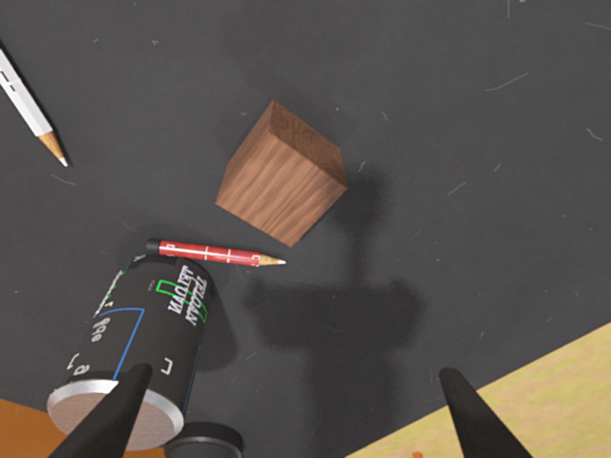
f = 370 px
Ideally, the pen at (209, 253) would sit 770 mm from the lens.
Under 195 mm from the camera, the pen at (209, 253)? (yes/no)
no

